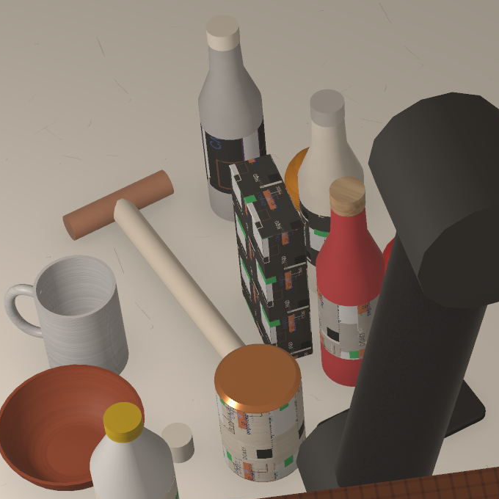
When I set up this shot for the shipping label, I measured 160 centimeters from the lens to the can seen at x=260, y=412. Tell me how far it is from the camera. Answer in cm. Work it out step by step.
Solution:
Depth = 160.0 cm (as stated)
Answer: 160.0 cm
